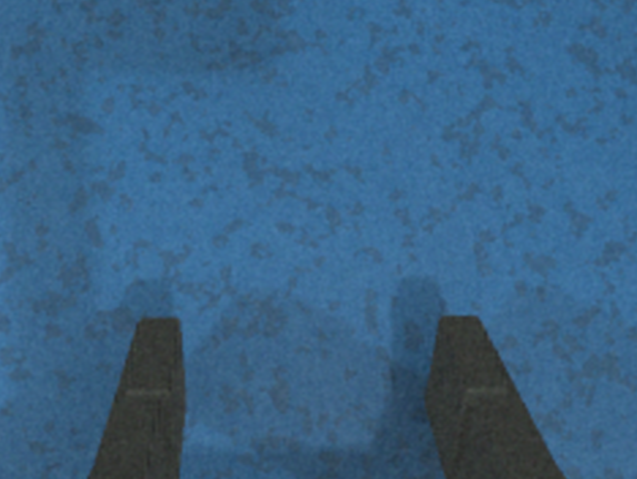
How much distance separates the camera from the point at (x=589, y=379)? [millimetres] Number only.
141

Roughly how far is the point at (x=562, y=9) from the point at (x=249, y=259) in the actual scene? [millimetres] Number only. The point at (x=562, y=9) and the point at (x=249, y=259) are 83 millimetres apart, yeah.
83

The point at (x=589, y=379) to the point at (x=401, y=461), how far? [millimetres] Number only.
39

